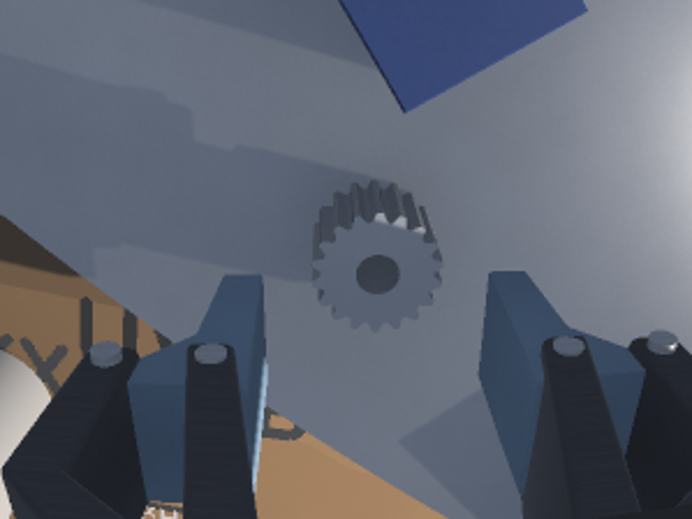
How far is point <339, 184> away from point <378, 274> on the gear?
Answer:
20 mm
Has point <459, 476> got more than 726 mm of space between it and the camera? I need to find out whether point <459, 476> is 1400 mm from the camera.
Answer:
No
